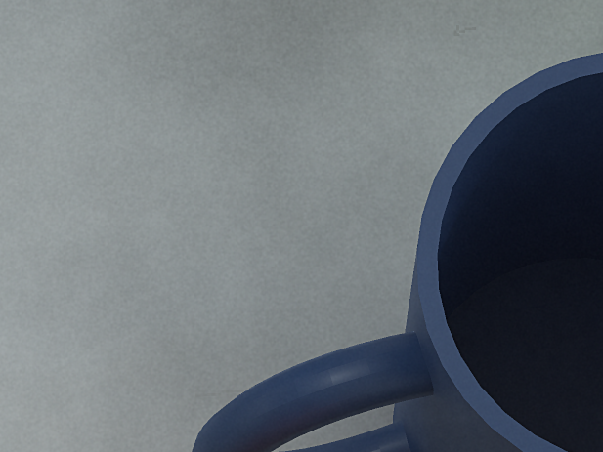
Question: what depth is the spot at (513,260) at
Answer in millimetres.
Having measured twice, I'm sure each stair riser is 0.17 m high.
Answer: 605 mm

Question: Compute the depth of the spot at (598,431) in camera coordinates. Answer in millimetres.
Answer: 605 mm

